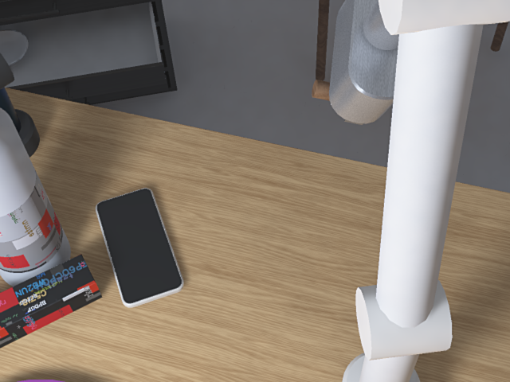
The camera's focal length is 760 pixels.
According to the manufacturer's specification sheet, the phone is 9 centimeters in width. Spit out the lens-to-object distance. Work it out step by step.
Real size ≈ 9.0 cm (as stated)
Endpoints: (109, 256), (168, 237)
Apparent size = sqrt((168 - 109)^2 + (256 - 237)^2) = 62 px
Depth = focal length * real size / apparent size = 760 * 9.0 / 62 = 110.3 cm
